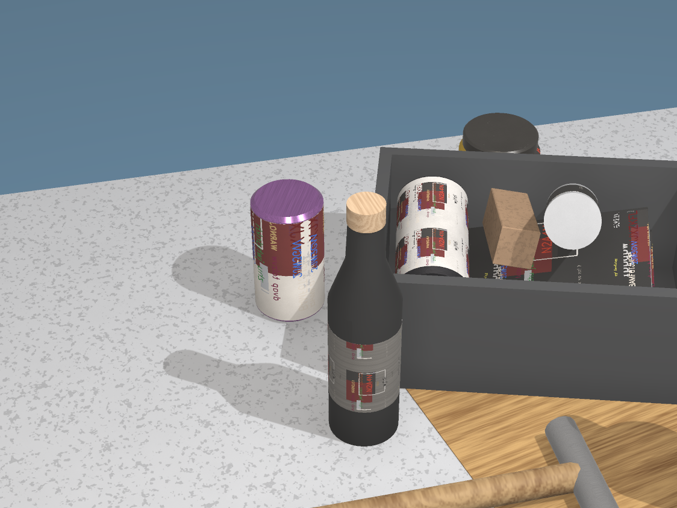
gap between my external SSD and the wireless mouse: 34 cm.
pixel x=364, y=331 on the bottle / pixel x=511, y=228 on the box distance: 18.4 cm
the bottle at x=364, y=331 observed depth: 105 cm
